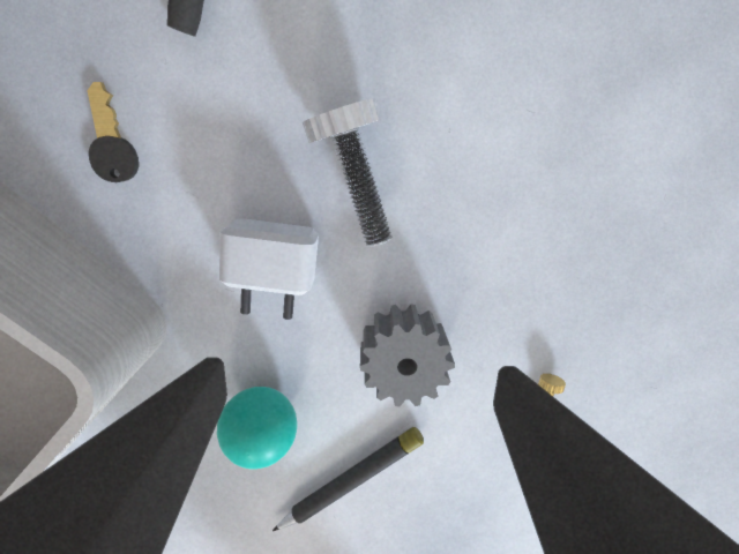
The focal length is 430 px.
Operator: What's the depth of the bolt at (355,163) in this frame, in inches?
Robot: about 6.5 inches
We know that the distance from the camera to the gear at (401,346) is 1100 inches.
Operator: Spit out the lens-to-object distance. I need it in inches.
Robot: That 1100 inches doesn't fit this picture. I'd estimate 7.4 inches.
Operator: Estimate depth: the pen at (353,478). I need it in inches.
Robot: about 9 inches
